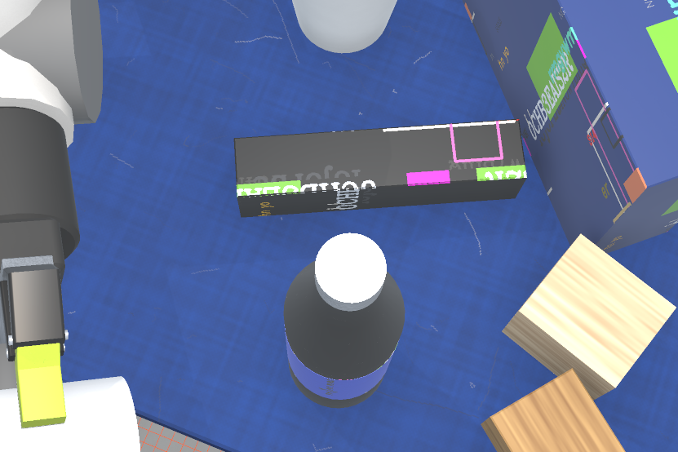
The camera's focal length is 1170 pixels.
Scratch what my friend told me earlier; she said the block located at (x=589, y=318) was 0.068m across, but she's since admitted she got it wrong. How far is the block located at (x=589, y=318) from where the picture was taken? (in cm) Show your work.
Physical span ≈ 6.6 cm
Edge pixels: (540, 283), (637, 357)
Span in pixels = √((637 - 540)² + (357 - 283)²) = 122 px
Depth = focal length × physical span / span in pixels = 1170 × 6.6 / 122 = 63.3 cm
